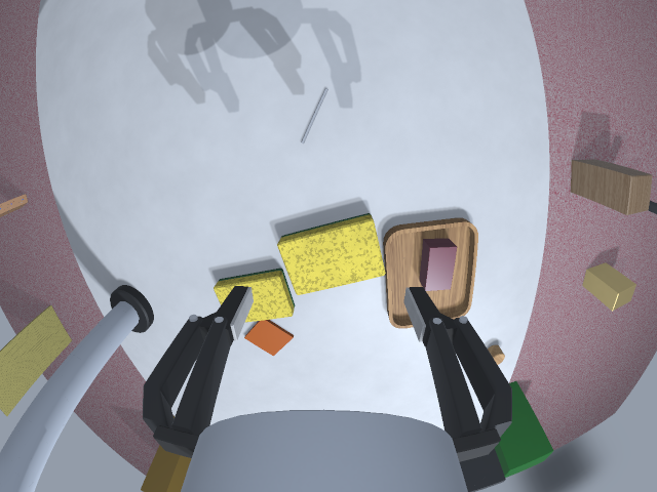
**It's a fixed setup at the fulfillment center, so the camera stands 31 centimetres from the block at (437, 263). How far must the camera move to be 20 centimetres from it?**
11 centimetres

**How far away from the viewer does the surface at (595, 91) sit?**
approx. 81.3 centimetres

